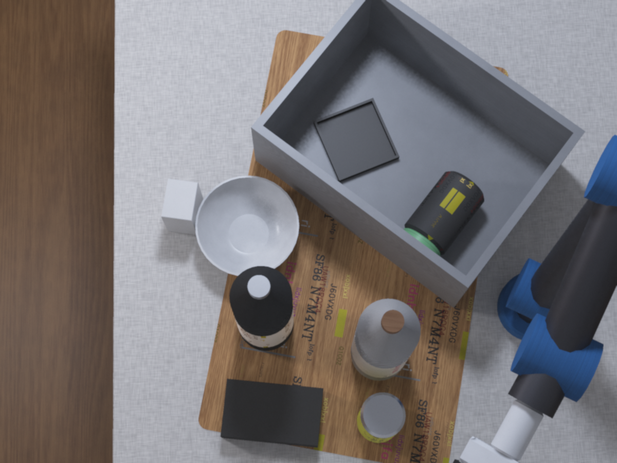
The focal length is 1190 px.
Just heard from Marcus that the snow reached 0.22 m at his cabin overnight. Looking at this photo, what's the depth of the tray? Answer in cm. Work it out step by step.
Real size: about 10.6 cm
Endpoints: (326, 152), (385, 127)
Apparent size = sqrt((385 - 326)^2 + (152 - 127)^2) = 64 px
Depth = focal length * real size / apparent size = 1190 * 10.6 / 64 = 197.1 cm
